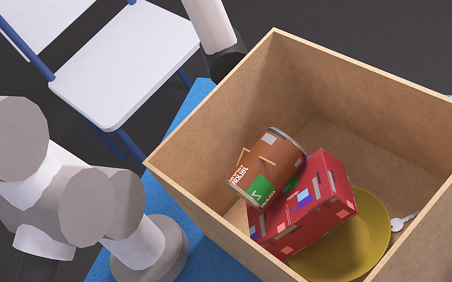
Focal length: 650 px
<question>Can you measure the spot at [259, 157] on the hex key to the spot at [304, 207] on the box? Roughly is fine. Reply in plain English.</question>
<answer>Roughly 10 centimeters.</answer>
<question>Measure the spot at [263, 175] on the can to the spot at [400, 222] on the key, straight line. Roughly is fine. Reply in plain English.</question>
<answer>Around 22 centimeters, point to point.</answer>
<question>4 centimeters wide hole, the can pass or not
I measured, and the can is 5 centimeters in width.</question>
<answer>no</answer>
